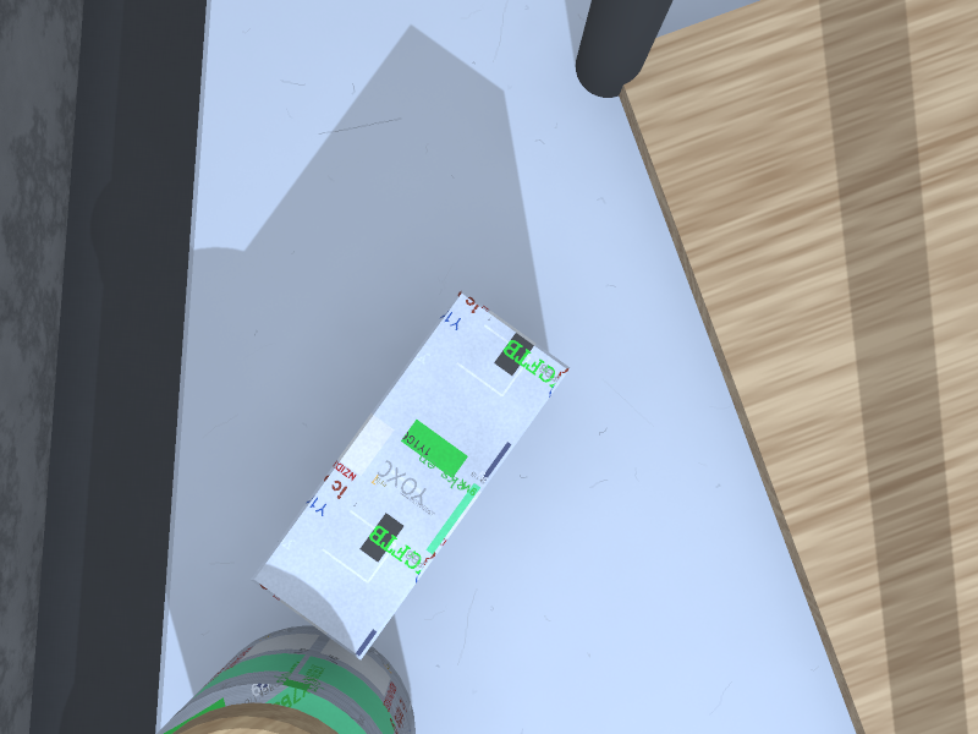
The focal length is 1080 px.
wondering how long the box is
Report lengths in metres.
About 0.087 m.
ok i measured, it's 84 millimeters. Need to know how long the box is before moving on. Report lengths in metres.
0.084 m.
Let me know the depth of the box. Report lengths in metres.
About 0.253 m.
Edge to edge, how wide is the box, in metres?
About 0.032 m.
